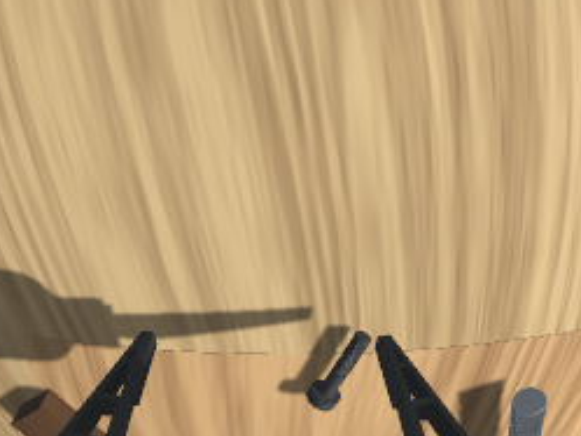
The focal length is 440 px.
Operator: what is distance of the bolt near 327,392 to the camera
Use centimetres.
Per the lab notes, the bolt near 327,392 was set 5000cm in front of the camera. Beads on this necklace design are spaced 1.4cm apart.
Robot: About 18.8cm, going by the photo. Is 5000cm a typo?
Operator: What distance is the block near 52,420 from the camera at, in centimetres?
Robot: ~18.8cm
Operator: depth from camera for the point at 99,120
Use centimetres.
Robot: ~14.4cm
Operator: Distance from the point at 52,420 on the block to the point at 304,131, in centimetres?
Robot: ~19cm
